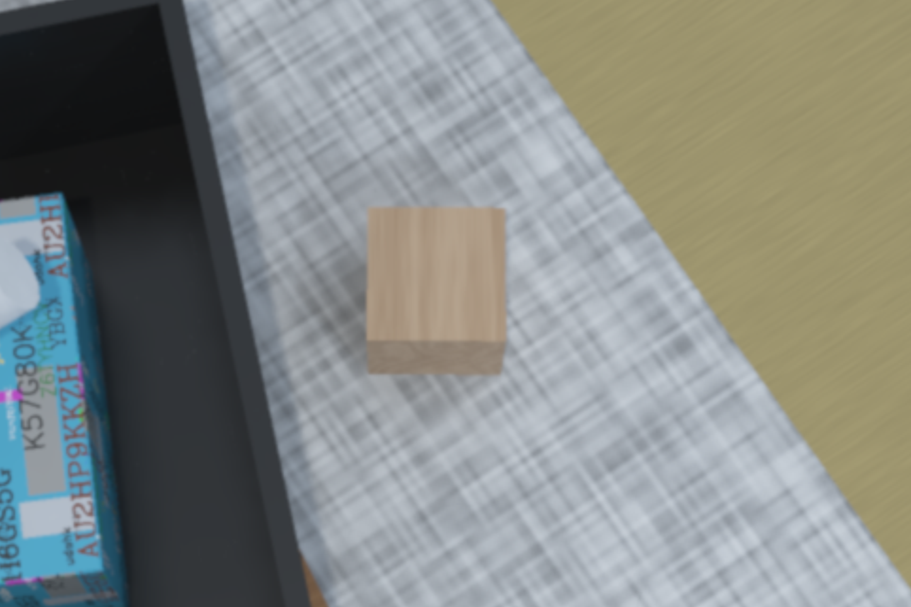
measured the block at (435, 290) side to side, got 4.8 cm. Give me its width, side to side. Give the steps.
Actual span = 4.8 cm (your figure)
No estimate is needed, so the answer is 4.8 cm.
